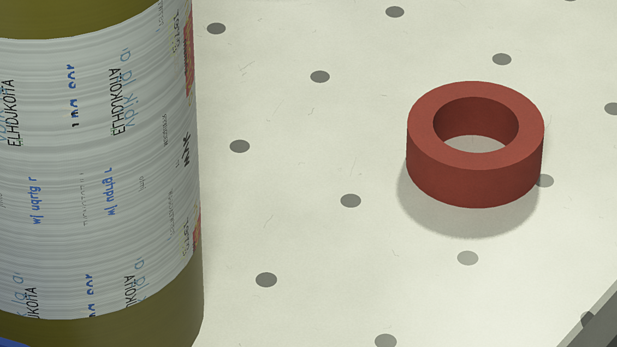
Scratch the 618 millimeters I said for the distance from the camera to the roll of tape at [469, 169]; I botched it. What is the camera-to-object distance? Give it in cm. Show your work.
Actual size: about 5.0 cm
Edges: (406, 138), (542, 150)
Apparent size = sqrt((542 - 406)^2 + (150 - 138)^2) = 137 px
Focal length: about 2290 px
Depth = focal length * actual size / apparent size = 2290 * 5.0 / 137 = 83.6 cm
